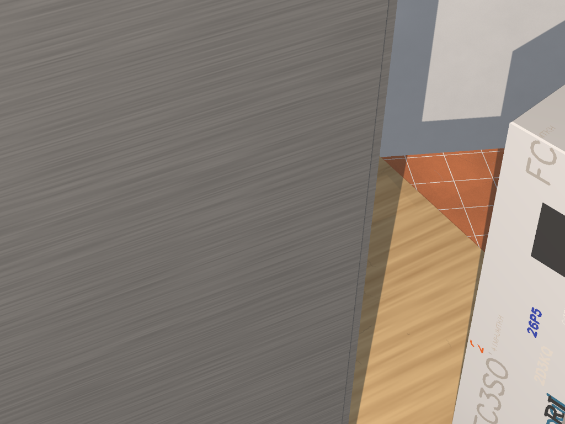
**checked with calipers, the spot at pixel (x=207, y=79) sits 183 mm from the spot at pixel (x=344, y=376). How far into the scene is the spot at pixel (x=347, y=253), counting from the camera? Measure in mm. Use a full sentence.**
Seen from the camera, the spot at pixel (x=347, y=253) lies at a depth of 537 mm.

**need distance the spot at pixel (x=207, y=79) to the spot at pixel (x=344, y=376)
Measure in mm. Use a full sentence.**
Measured in 3D, the distance from the spot at pixel (x=207, y=79) to the spot at pixel (x=344, y=376) is 183 mm.

